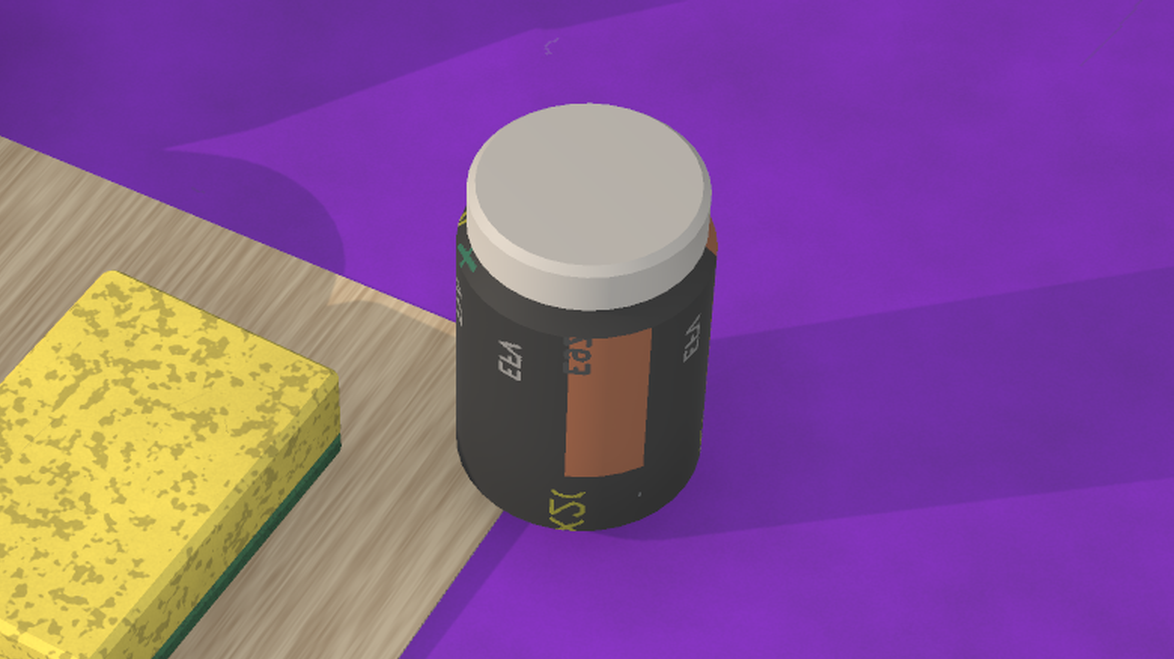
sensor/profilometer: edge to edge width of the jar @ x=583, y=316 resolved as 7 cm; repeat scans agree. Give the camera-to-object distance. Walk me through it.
Physical size = 7.0 cm (from the question)
Endpoints: (456, 317), (711, 317)
Size in pixels = 711 - 456 = 255 px
Focal length ~ 3380 px
Depth = focal length * physical size / size in pixels = 3380 * 7.0 / 255 = 92.8 cm
